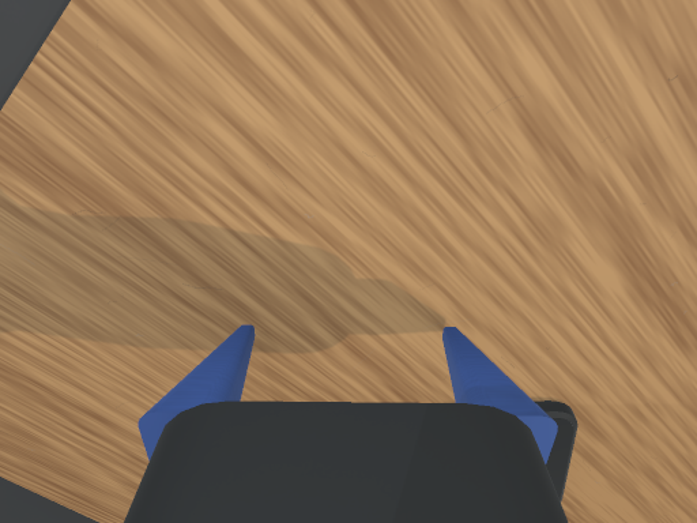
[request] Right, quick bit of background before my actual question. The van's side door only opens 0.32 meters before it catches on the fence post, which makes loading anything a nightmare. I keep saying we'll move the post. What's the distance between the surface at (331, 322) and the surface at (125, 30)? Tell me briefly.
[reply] Approximately 0.108 meters.
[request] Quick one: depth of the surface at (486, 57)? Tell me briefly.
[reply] The surface at (486, 57) sits about 0.12 meters away.
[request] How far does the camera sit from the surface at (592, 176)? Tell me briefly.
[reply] I'd estimate 0.137 meters.
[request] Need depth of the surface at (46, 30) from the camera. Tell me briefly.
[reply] It's about 0.124 meters away.
